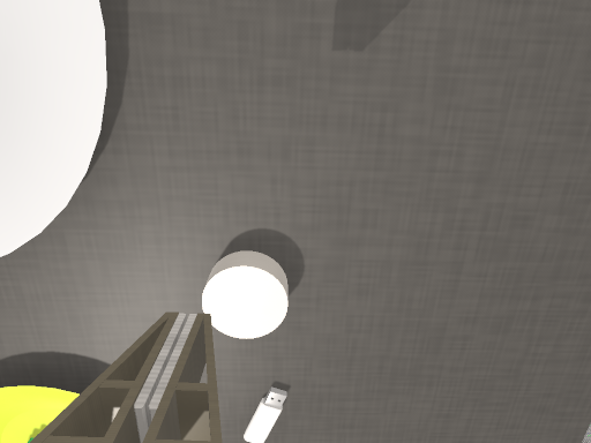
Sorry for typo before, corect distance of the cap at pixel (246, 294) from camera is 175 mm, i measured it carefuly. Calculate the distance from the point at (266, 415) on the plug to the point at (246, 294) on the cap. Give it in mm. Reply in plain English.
92 mm
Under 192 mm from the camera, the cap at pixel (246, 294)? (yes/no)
yes
